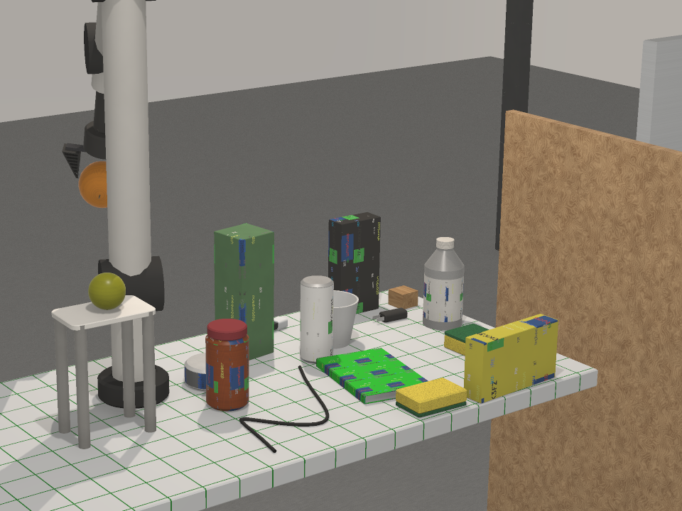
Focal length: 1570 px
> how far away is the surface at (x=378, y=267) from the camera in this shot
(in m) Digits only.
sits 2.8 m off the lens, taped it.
2.8
